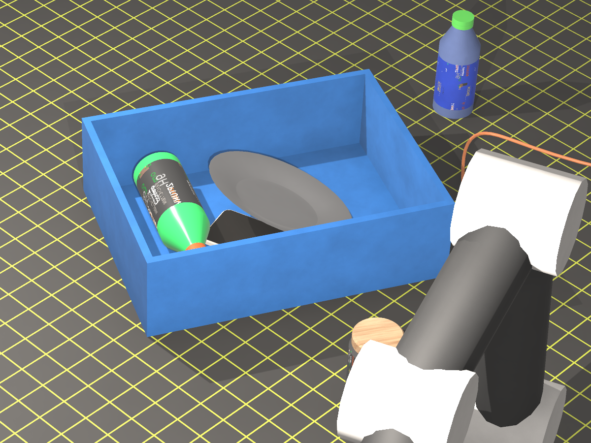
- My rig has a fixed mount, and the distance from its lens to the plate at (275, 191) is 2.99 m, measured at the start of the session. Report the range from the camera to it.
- 2.99 m.
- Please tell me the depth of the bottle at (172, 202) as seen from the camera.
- 2.89 m.
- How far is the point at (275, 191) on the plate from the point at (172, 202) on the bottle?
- 0.18 m.
